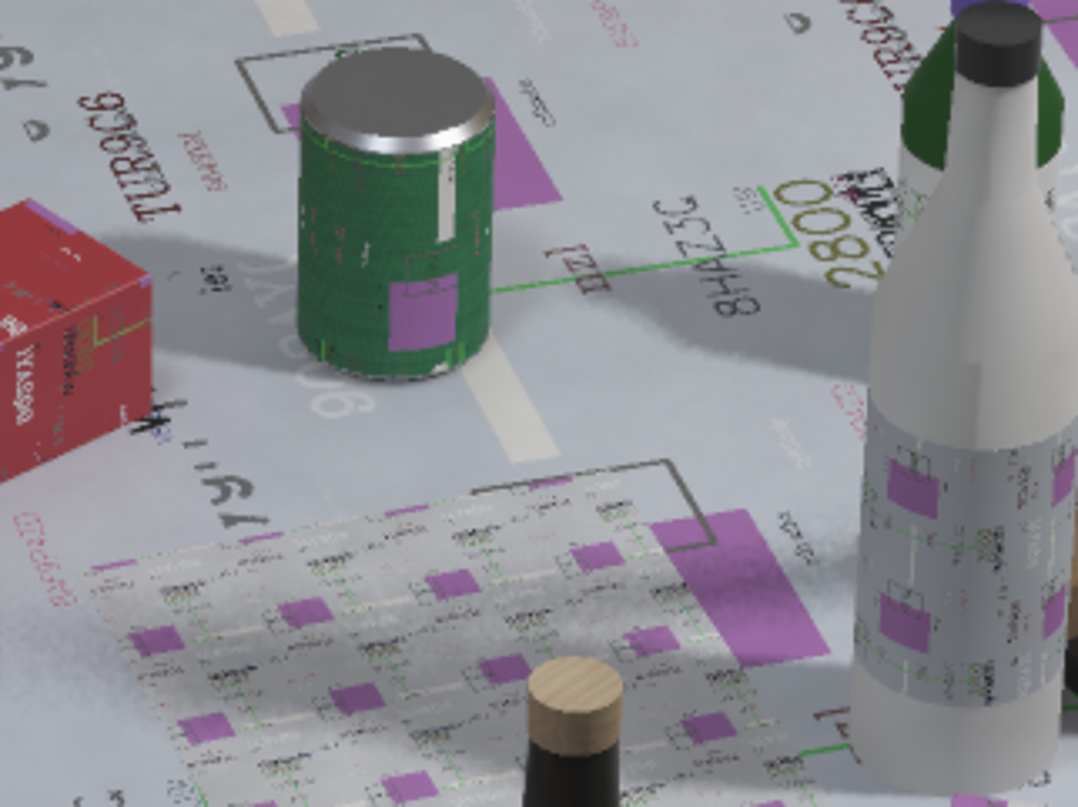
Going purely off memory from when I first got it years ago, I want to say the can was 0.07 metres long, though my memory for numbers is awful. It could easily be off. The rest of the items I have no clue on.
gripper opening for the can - 0.07 metres
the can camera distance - 3.19 metres
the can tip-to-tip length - 0.13 metres
